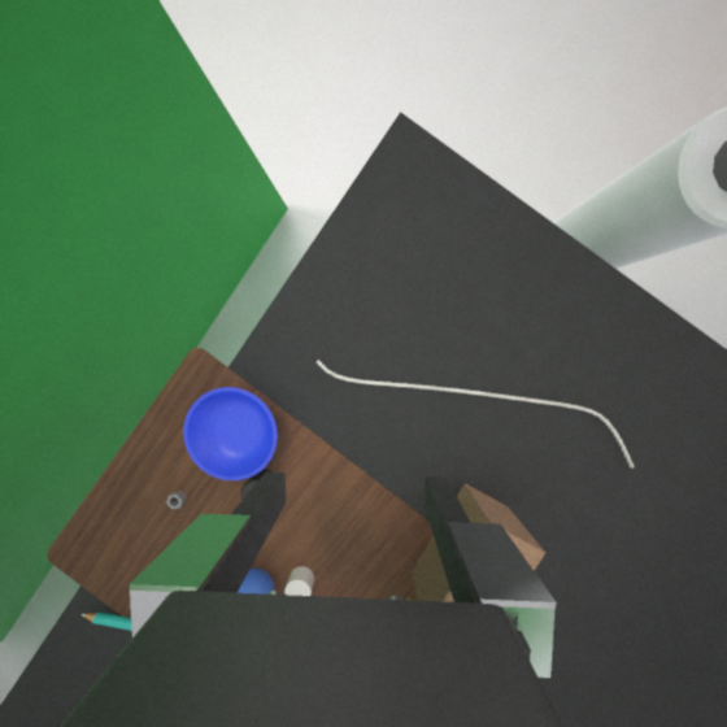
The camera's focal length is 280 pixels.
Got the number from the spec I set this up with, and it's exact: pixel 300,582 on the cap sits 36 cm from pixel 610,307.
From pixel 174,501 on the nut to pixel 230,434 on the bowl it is 8.6 cm.
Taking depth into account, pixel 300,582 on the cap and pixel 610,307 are 36 cm apart.
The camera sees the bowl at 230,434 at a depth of 25.3 cm.
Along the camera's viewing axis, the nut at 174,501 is 26.1 cm out.
